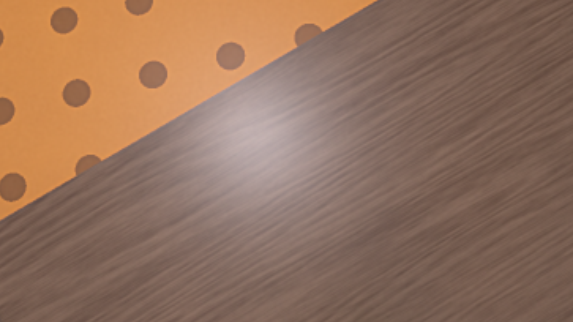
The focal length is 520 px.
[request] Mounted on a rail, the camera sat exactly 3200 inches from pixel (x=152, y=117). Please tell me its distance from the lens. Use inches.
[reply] 3200 inches can't be right. It looks like about 13.4 inches.
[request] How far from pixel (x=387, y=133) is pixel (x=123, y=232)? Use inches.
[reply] Approx. 6.9 inches
